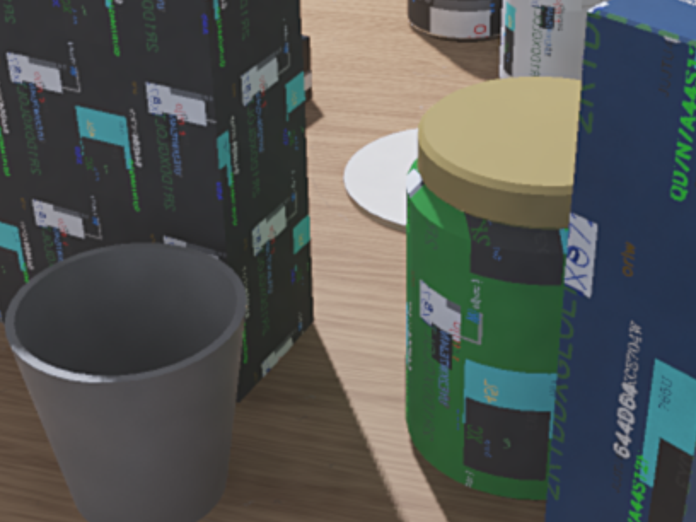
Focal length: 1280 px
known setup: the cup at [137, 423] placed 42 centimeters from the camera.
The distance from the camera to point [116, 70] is 46.2 centimeters.
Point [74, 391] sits 41.1 centimeters from the camera.
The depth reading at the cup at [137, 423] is 42 centimeters.
